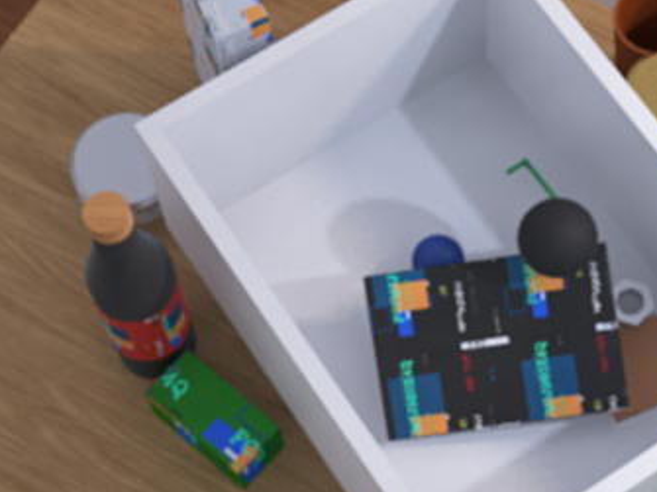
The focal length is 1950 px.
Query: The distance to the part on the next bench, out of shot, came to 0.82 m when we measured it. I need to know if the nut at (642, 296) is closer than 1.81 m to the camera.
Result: Yes
